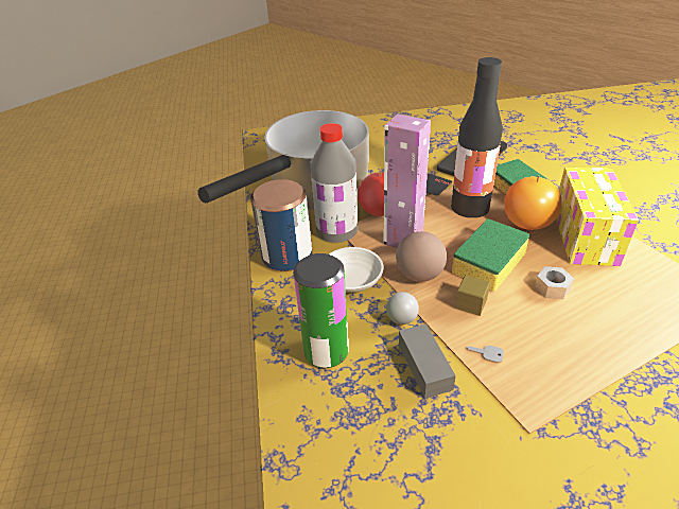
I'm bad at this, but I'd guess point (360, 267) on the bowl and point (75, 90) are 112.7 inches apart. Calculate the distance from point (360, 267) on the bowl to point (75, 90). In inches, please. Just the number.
147.3
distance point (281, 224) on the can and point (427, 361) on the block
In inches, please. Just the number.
10
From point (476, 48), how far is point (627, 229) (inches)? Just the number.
125.5
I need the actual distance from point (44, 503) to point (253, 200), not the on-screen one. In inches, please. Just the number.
49.5
